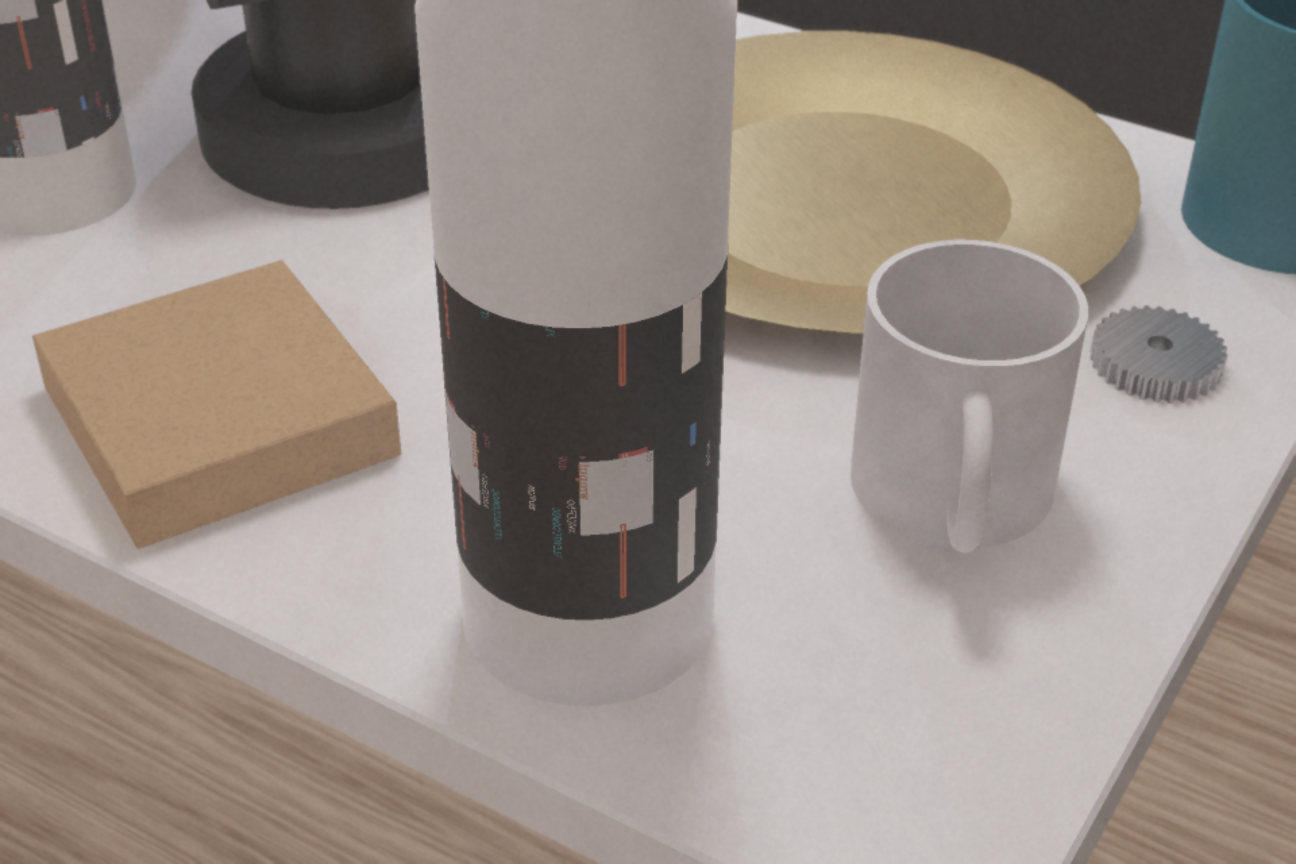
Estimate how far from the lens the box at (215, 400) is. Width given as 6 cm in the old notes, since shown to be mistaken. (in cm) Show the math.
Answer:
True size ≈ 11.0 cm
Edge pixels: (77, 445), (351, 347)
Size in pixels = √((351 - 77)² + (445 - 347)²) = 291 px
Focal length ≈ 1890 px
Distance from the camera = focal length · true size / size in pixels = 1890 · 11.0 / 291 = 71.4 cm
